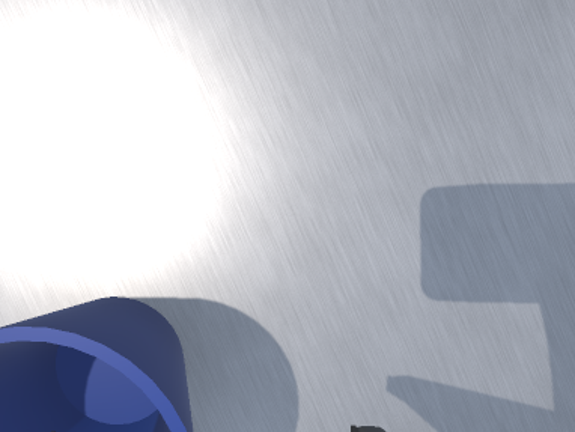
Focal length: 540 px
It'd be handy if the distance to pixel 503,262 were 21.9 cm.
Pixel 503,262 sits 19.7 cm from the camera.
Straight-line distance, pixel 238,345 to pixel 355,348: 4.1 cm.
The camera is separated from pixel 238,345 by 18.9 cm.
